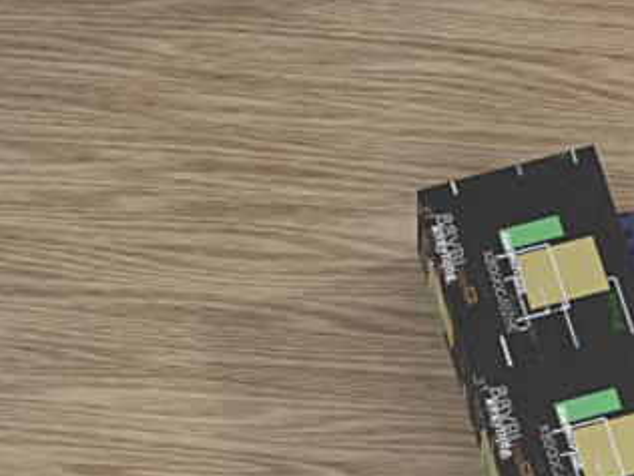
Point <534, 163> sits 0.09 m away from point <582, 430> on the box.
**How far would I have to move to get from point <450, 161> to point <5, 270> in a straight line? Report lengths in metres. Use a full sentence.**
The Euclidean distance from point <450, 161> to point <5, 270> measures 0.15 m.

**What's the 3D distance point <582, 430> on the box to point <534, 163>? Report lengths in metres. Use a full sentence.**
The segment joining point <582, 430> on the box and point <534, 163> has a length of 0.09 m.

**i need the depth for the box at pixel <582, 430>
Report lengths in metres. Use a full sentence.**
The depth at the box at pixel <582, 430> is 1.06 m.

